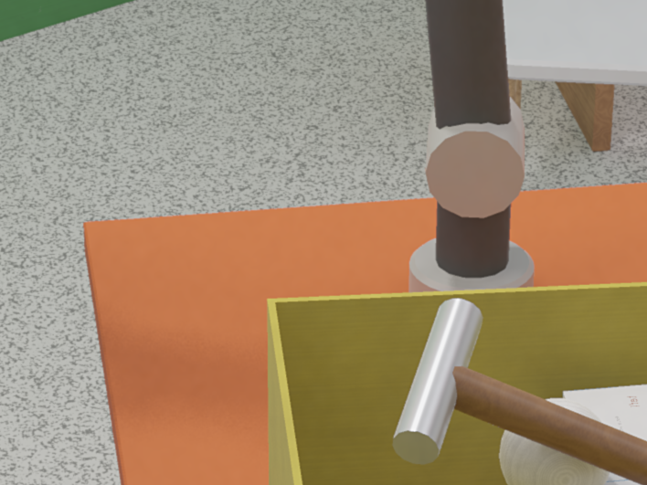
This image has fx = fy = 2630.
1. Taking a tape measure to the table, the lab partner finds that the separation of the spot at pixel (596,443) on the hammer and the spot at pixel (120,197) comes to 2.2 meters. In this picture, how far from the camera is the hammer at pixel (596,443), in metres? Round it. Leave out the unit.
1.2
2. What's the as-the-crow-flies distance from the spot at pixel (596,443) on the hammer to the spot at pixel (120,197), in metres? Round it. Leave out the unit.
2.2
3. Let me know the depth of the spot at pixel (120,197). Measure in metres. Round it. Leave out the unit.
3.4
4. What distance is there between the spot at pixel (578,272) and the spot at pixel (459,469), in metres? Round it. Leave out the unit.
0.4
